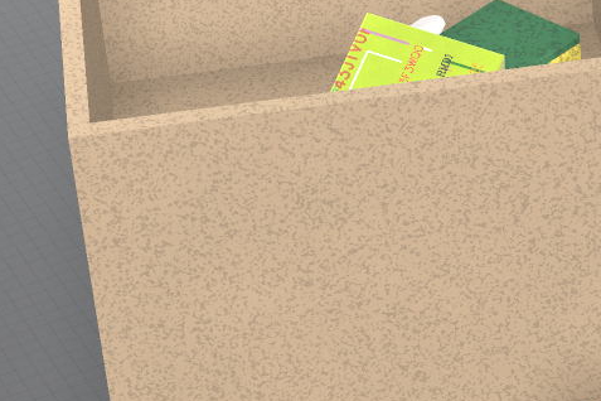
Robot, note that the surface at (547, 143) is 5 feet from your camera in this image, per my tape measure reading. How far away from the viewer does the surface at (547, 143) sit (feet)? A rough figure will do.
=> 5
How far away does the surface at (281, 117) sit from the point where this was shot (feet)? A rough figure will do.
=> 5
